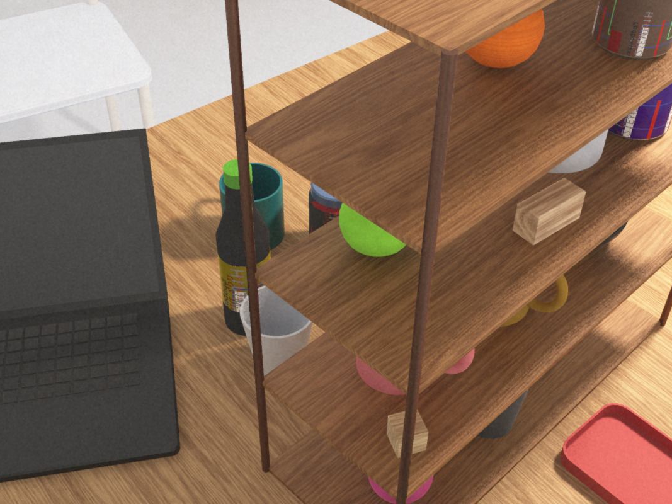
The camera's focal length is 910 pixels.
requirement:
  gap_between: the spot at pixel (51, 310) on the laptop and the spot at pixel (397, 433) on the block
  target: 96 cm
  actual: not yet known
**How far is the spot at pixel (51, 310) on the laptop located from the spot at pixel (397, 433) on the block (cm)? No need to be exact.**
~52 cm

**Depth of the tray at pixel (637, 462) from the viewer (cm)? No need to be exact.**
~96 cm

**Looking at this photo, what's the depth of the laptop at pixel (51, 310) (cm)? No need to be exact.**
~110 cm

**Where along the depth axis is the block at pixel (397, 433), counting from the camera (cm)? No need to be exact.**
~78 cm

